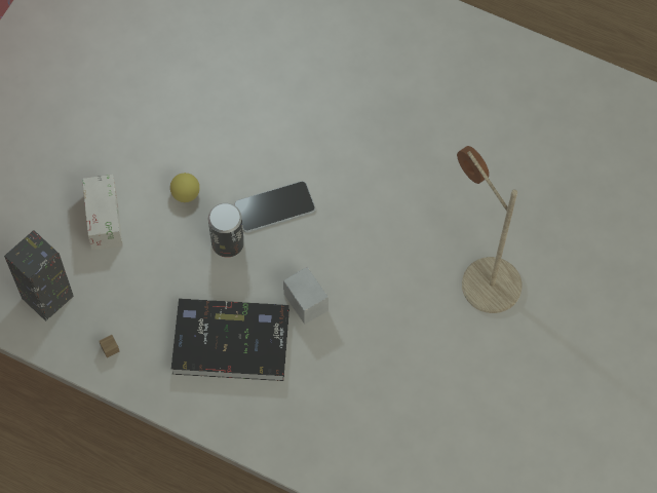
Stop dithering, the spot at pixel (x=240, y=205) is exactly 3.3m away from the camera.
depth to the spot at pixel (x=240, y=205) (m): 3.3
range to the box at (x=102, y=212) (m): 3.22
